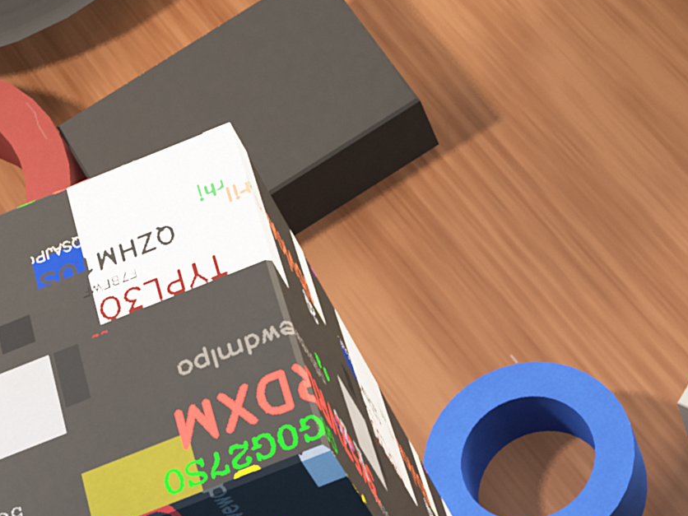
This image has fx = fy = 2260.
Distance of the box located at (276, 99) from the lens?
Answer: About 59.5 cm from the camera.
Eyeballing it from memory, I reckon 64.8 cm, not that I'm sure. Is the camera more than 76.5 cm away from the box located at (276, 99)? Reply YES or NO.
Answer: NO
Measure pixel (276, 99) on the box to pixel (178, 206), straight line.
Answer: ~27.2 cm
